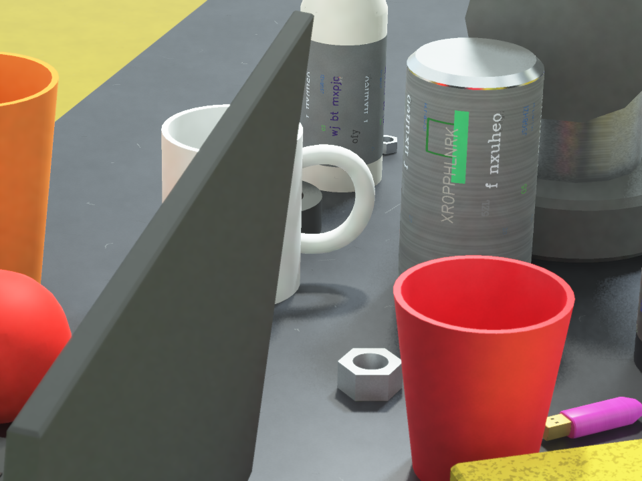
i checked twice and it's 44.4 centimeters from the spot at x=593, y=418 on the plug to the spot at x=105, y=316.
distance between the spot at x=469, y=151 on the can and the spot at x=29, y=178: 22.6 centimeters
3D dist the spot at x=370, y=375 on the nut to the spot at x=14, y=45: 292.7 centimeters
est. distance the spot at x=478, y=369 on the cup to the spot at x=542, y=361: 2.9 centimeters
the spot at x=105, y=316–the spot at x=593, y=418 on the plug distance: 44.4 centimeters
